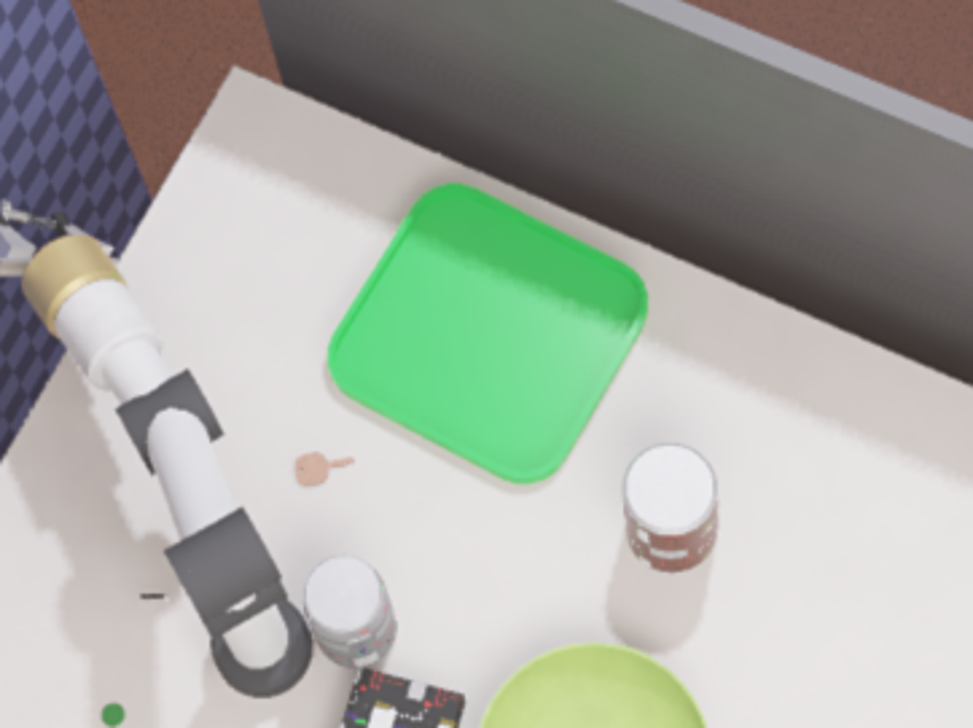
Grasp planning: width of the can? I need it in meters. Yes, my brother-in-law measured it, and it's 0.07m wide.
0.07
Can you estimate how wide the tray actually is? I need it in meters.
0.22
